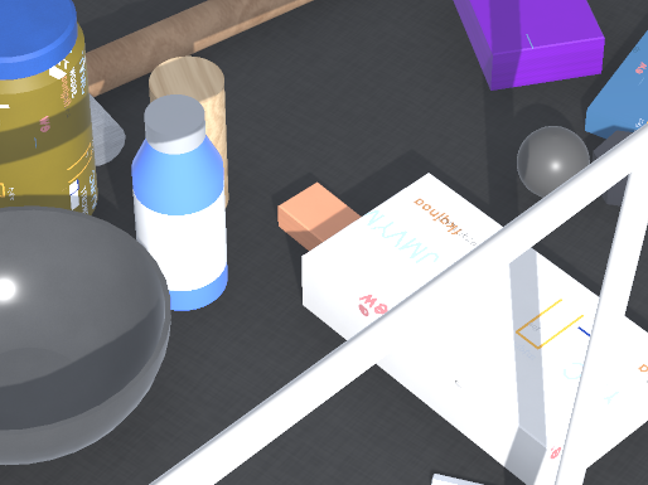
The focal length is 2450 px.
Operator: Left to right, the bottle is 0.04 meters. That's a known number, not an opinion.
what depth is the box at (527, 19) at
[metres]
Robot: It's 1.25 meters away.
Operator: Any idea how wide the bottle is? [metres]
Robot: 0.04 meters wide.
